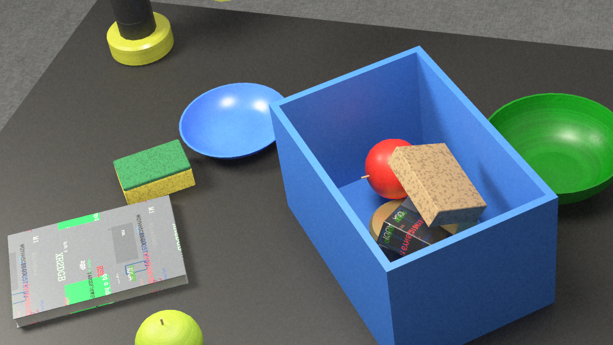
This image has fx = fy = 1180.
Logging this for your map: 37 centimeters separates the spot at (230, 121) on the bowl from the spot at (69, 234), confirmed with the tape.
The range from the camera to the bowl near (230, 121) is 214 centimeters.
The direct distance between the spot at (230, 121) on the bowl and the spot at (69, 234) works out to 37 centimeters.
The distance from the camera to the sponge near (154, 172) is 200 centimeters.
